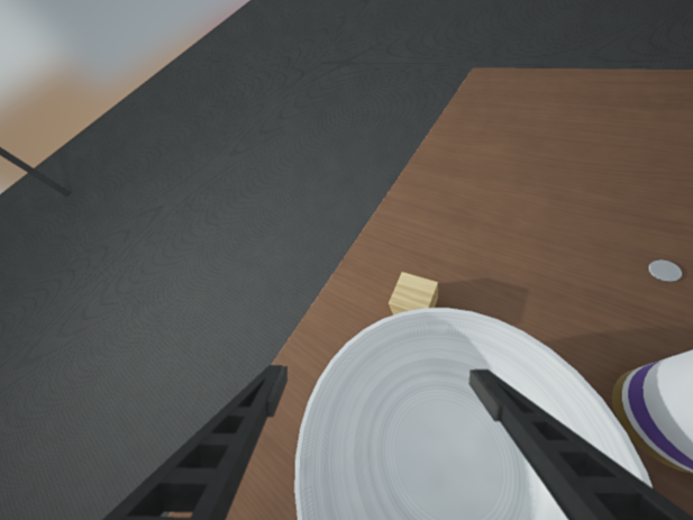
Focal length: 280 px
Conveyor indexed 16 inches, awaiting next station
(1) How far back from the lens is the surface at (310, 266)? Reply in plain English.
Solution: The depth of the surface at (310, 266) is 49.1 inches.
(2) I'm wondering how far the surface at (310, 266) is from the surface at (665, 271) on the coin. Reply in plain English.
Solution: Measured in 3D, the distance from the surface at (665, 271) on the coin to the surface at (310, 266) is 43.3 inches.
